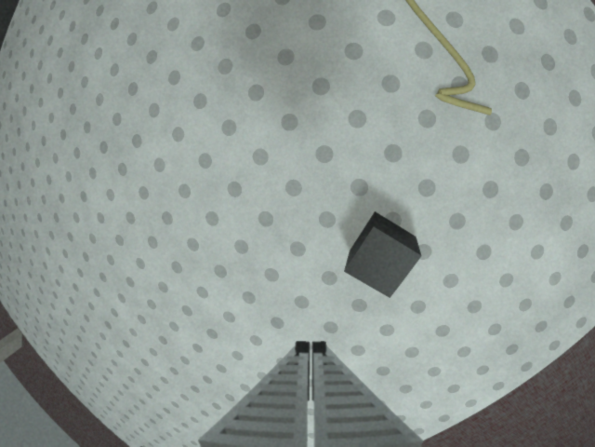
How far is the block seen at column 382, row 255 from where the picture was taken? ~22.3 centimetres
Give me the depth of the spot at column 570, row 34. ~16.4 centimetres
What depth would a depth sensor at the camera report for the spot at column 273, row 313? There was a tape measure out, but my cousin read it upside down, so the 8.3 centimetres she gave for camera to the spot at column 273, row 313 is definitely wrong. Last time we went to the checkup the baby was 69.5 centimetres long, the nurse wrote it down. ~31.3 centimetres
